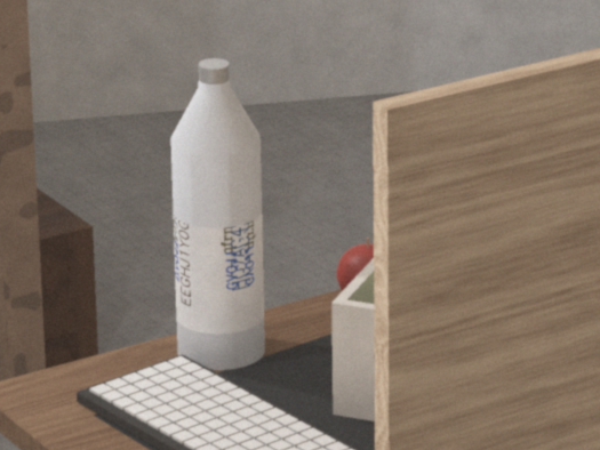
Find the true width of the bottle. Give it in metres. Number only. 0.09
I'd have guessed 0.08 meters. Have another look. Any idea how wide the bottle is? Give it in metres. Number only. 0.09
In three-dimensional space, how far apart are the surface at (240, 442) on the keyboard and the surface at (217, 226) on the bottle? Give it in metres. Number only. 0.24
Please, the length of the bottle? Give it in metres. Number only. 0.32
